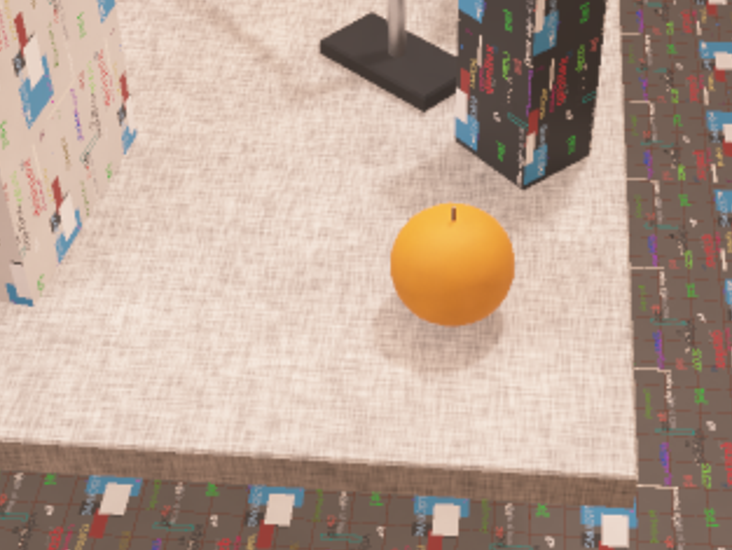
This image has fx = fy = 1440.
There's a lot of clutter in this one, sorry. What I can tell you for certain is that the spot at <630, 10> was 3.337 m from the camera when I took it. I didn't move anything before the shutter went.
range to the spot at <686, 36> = 3.254 m
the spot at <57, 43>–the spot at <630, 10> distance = 2.373 m
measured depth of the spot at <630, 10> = 3.337 m
